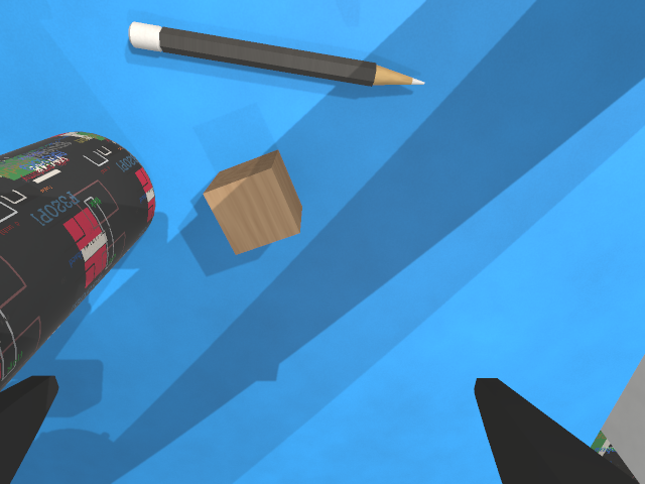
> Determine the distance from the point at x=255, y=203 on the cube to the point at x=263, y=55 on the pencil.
About 0.055 m.
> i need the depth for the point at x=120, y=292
That's 0.202 m.
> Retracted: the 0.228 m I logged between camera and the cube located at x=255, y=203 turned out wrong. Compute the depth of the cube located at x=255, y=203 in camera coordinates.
The camera is 0.151 m from the cube located at x=255, y=203.
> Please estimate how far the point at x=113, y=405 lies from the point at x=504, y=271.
It comes to 0.238 m.
